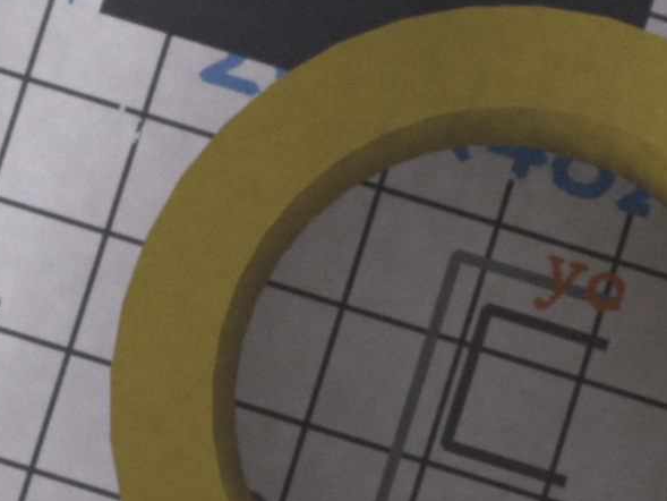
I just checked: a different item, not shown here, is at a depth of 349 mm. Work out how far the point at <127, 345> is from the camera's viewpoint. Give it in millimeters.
347 mm.

